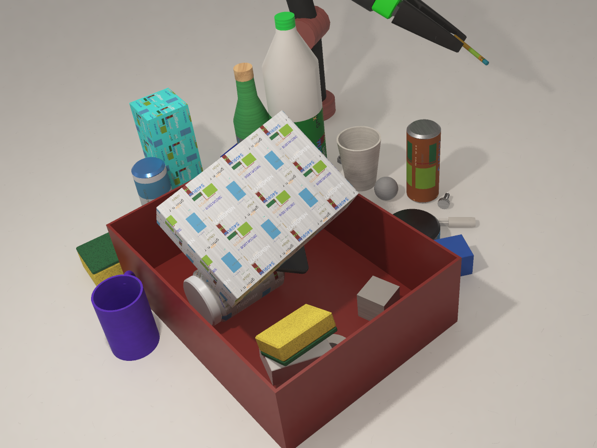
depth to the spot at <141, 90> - 1563mm
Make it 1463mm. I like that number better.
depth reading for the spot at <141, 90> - 1563mm
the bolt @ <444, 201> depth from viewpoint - 1146mm
